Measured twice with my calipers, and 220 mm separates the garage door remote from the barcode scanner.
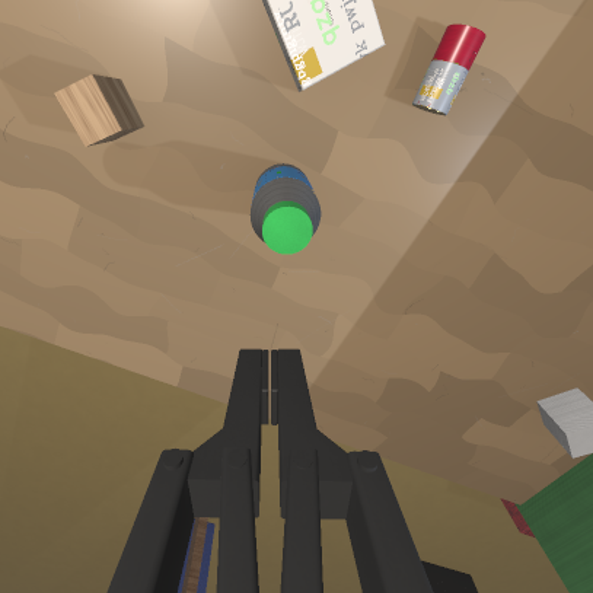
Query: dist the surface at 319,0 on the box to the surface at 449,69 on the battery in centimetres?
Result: About 9.8 cm.
